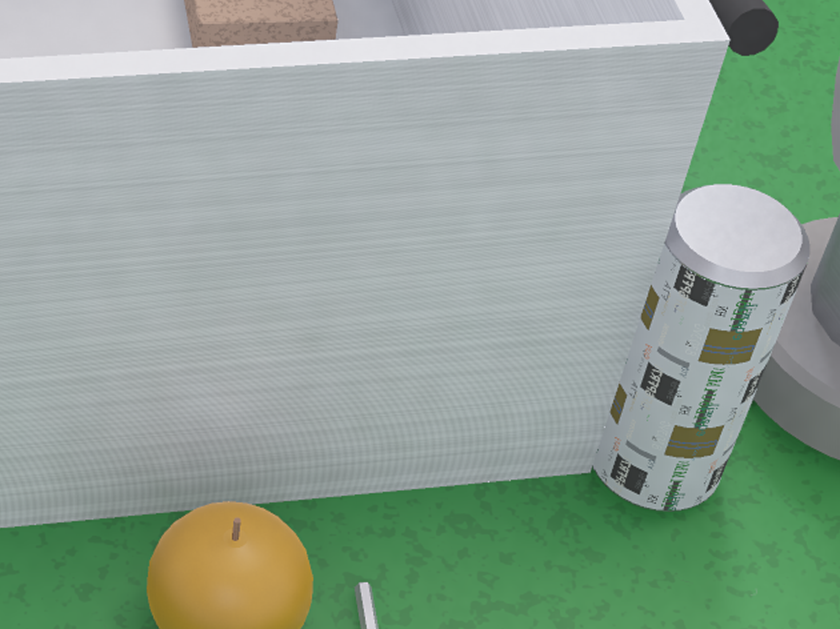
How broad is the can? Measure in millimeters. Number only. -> 48
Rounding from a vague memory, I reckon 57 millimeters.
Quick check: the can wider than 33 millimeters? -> Yes.
